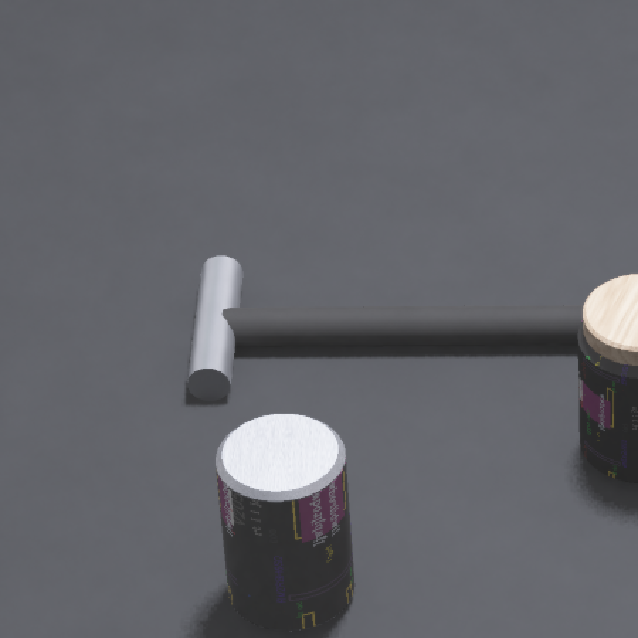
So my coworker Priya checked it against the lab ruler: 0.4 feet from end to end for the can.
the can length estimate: 0.4 feet
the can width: 0.2 feet
